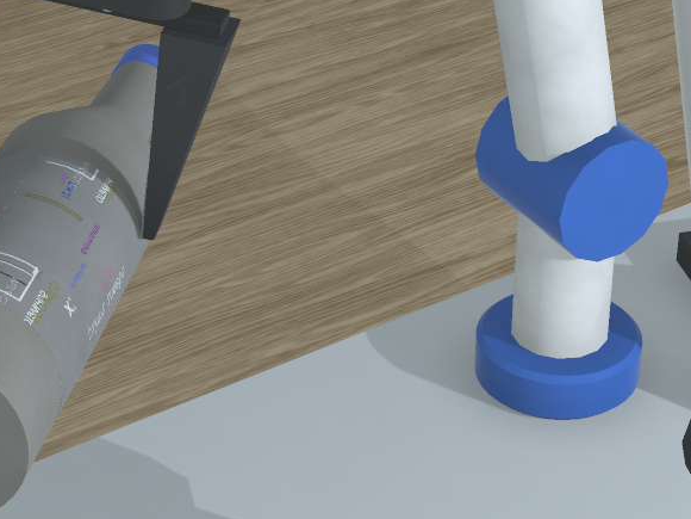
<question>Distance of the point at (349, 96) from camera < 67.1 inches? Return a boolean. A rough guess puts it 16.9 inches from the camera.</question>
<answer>false</answer>
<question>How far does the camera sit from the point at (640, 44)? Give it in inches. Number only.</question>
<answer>130.7</answer>
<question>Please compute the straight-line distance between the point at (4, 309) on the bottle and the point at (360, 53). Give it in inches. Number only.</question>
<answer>98.7</answer>
